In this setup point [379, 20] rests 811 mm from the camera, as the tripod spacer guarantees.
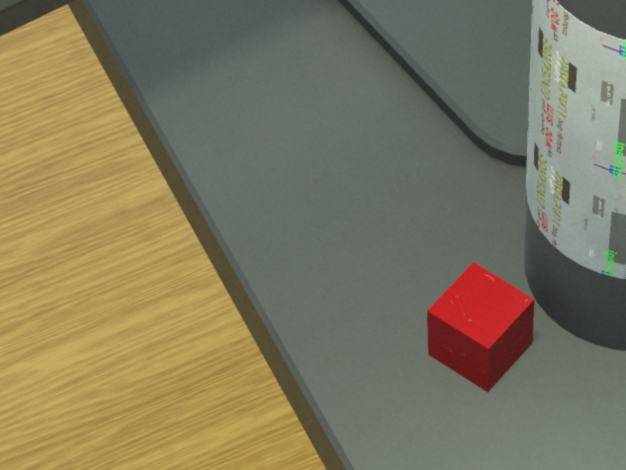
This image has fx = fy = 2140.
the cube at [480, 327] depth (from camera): 702 mm.
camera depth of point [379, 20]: 811 mm.
